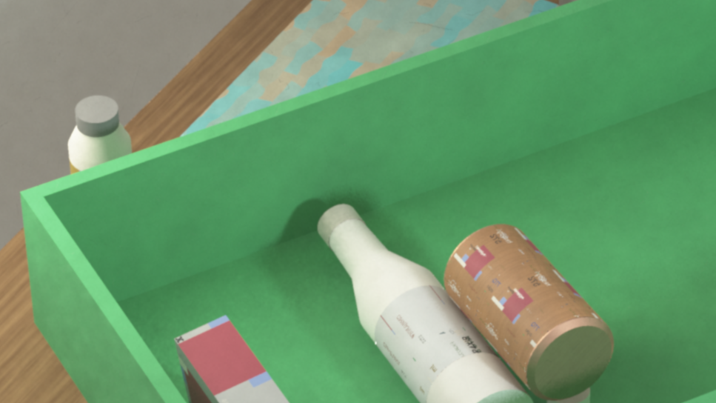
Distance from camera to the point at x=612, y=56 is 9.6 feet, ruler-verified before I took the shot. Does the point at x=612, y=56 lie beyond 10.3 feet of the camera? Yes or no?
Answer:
no
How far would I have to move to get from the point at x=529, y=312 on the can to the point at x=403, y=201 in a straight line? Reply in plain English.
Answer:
Measured point to point, the point at x=529, y=312 on the can and the point at x=403, y=201 are 0.9 feet apart.
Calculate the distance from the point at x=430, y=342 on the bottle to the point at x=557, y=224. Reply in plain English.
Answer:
The point at x=430, y=342 on the bottle and the point at x=557, y=224 are 0.7 feet apart.
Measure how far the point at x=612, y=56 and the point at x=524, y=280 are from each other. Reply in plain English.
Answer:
Straight-line distance, the point at x=612, y=56 to the point at x=524, y=280: 1 foot.
